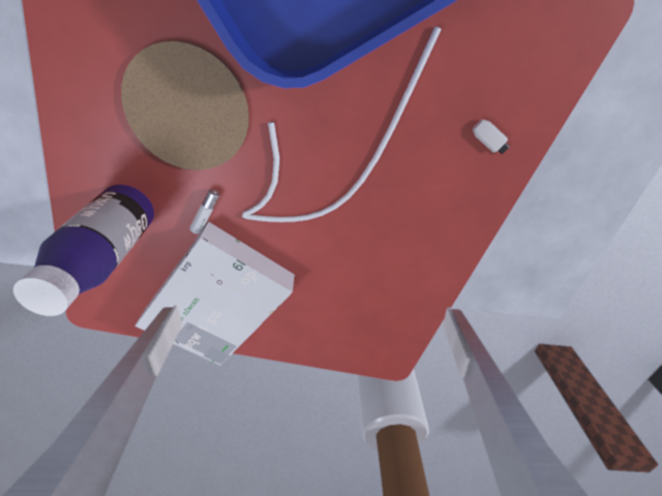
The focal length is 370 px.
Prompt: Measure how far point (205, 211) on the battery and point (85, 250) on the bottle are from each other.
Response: roughly 9.7 cm

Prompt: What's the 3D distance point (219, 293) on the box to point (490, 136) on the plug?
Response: roughly 27 cm

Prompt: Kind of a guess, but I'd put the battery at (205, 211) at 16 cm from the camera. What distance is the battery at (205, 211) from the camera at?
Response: roughly 31.7 cm

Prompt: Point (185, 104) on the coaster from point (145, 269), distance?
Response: roughly 17.1 cm

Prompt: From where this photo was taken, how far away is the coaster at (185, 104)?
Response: roughly 27.5 cm

